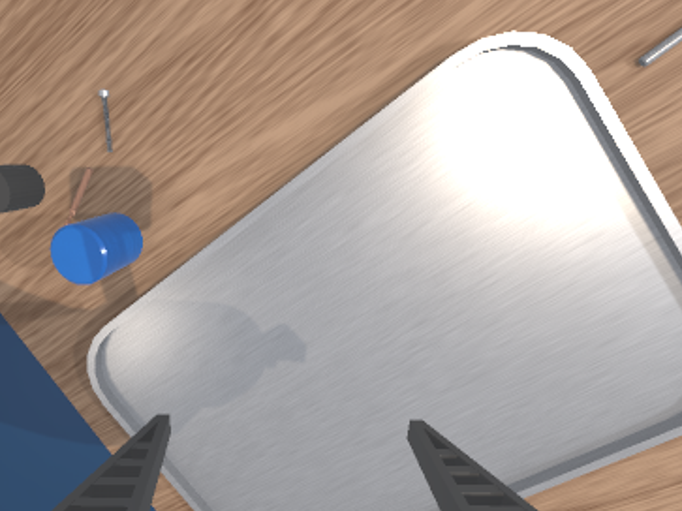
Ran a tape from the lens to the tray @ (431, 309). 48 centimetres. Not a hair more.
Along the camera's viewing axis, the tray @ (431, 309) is 48 centimetres out.
